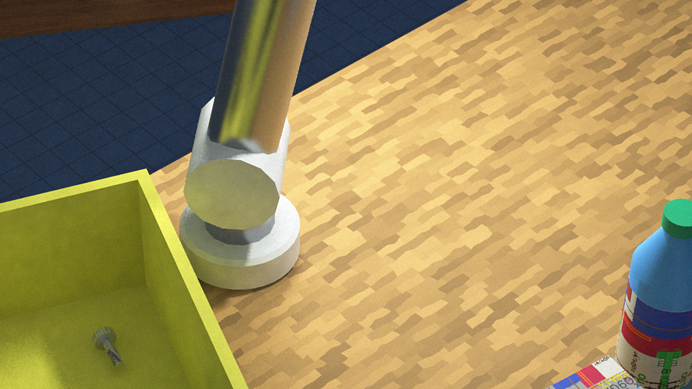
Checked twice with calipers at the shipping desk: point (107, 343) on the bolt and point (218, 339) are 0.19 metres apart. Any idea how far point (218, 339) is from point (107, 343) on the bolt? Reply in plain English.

0.19 metres

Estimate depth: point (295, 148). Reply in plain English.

1.9 metres from the camera.

